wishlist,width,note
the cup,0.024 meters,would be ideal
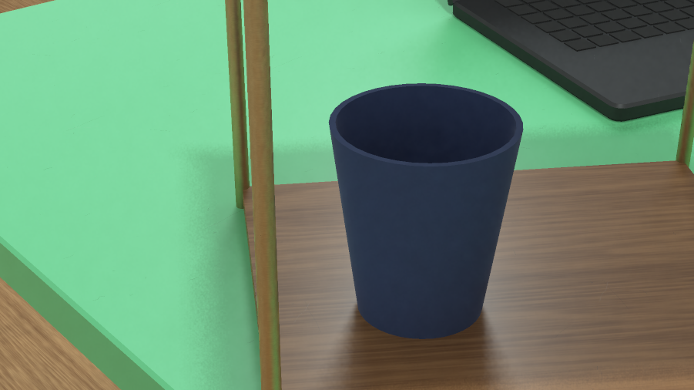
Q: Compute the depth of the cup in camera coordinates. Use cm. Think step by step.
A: True size ≈ 7.3 cm
Opposite edges: (344, 222), (507, 197)
Size in pixels = √((507 - 344)² + (222 - 197)²) = 165 px
Focal length ≈ 1280 px
Distance from the camera = focal length · true size / size in pixels = 1280 · 7.3 / 165 = 56.6 cm
